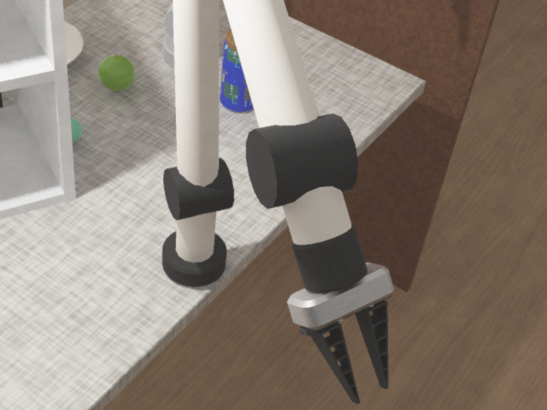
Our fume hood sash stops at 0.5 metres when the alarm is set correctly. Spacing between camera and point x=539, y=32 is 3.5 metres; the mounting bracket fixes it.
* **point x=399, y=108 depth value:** 1.72 metres.
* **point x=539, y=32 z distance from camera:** 3.5 metres.
